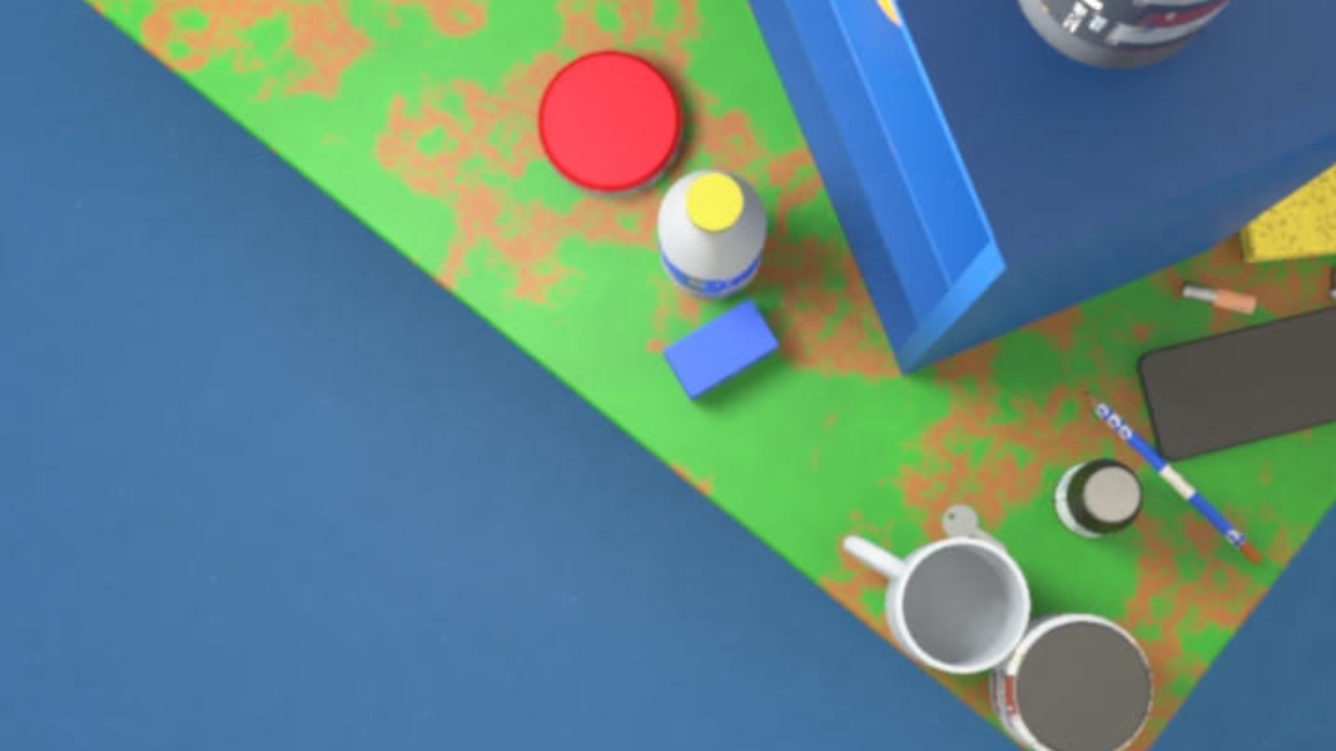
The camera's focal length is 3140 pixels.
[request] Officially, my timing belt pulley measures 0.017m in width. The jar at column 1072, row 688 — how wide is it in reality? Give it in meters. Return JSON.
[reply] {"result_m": 0.08}
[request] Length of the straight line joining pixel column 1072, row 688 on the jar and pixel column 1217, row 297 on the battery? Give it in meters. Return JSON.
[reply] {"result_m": 0.28}
